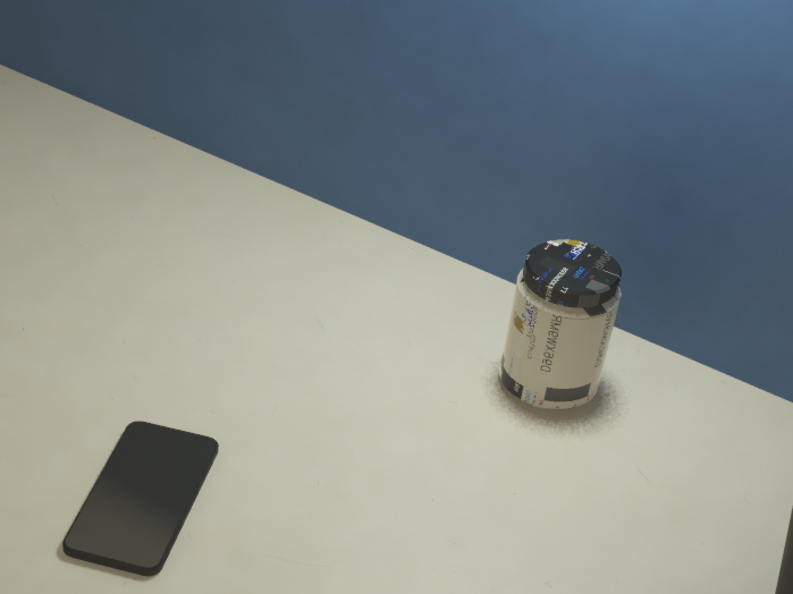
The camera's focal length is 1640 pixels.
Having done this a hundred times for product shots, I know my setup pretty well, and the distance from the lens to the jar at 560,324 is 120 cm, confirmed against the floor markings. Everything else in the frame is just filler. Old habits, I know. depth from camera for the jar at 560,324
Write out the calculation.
Distance from the camera ≈ 120.0 cm (from the question)
No estimate is needed, so the answer is 120.0 cm.
